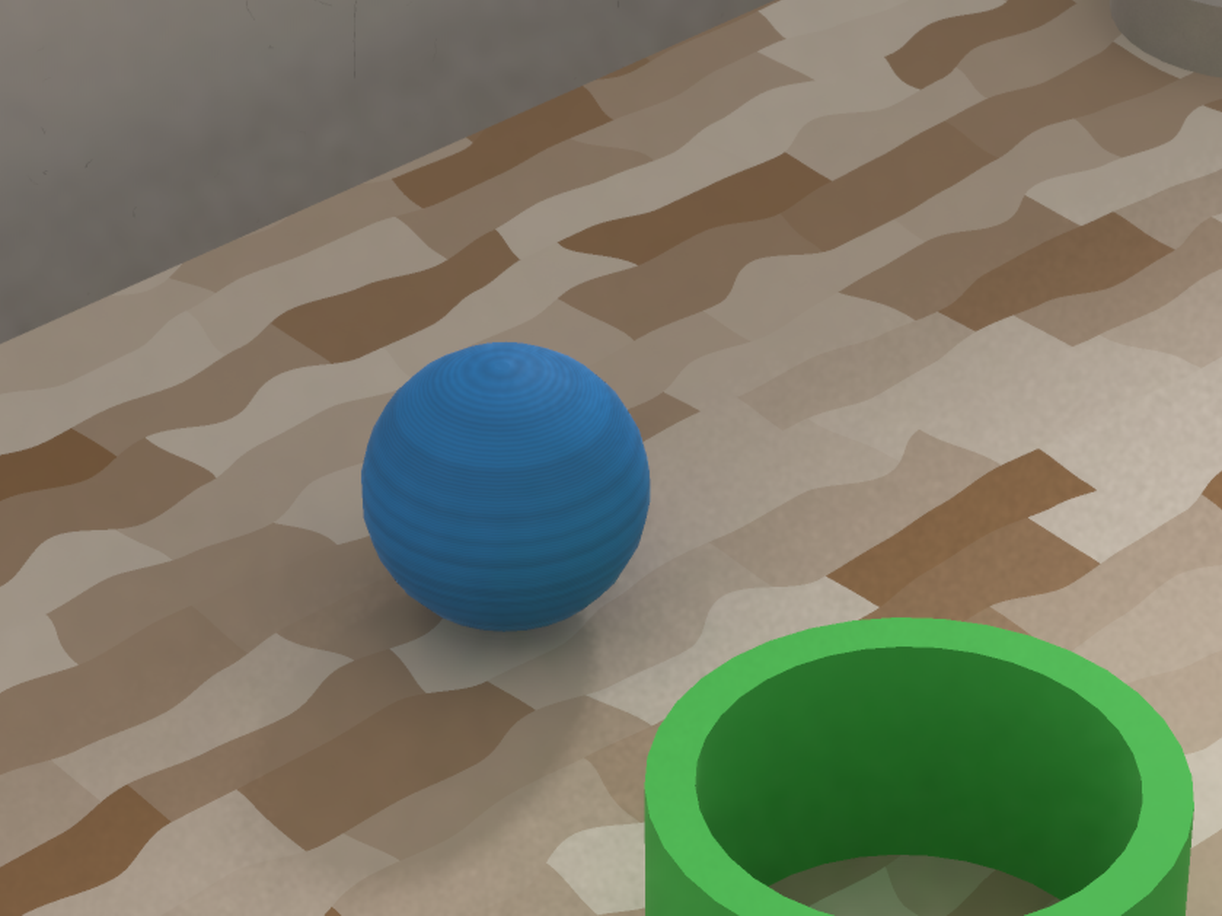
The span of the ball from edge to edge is 2.2 inches.
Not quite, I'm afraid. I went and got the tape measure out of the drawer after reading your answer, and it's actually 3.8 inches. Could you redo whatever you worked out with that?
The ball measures 3.8 inches across.
